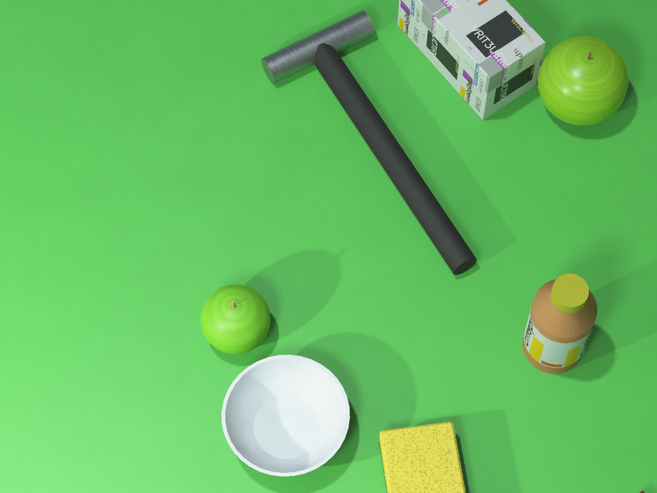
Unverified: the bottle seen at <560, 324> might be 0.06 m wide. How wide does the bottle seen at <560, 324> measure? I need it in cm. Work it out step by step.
Depth ≈ 134.8 cm
Endpoints: (529, 313), (590, 333)
Span in the image = √((590 - 529)² + (333 - 313)²) = 64 px
Focal length ≈ 1620 px
Physical span = depth × span in the image / focal length = 134.8 × 64 / 1620 = 5.3 cm
